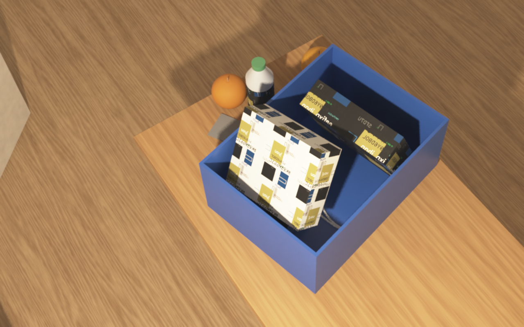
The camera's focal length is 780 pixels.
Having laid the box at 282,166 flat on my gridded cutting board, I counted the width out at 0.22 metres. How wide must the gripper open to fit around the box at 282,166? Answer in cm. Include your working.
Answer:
True size = 22.0 cm, as given
So the width is 22.0 cm.
